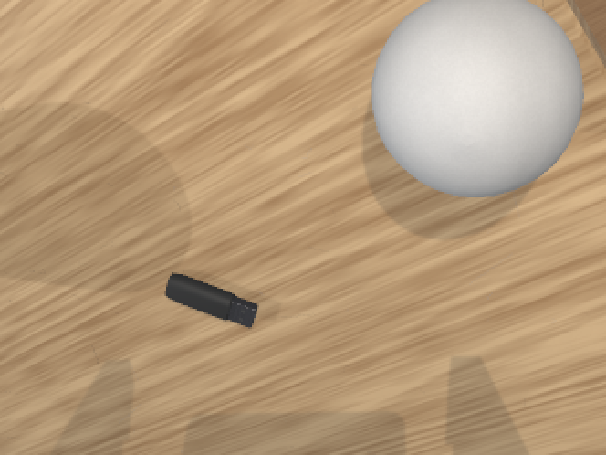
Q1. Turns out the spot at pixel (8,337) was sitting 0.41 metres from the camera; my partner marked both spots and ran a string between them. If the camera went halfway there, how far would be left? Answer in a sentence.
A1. That comes to 0.205 metres.

